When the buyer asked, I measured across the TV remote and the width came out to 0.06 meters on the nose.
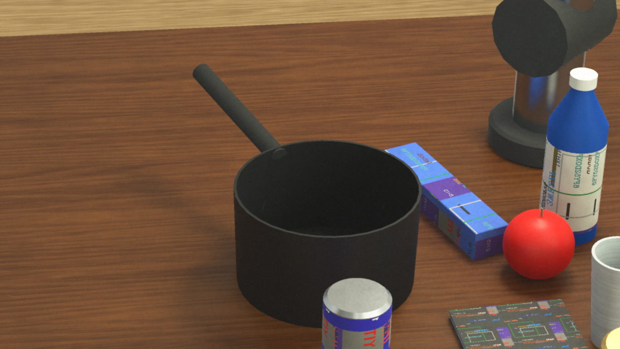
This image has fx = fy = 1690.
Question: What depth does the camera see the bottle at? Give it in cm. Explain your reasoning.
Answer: Physical span ≈ 6.6 cm
Endpoints: (545, 152), (604, 159)
Span in pixels = √((604 − 545)² + (159 − 152)²) = 59 px
Depth = focal length × physical span / span in pixels = 1690 × 6.6 / 59 = 189.1 cm
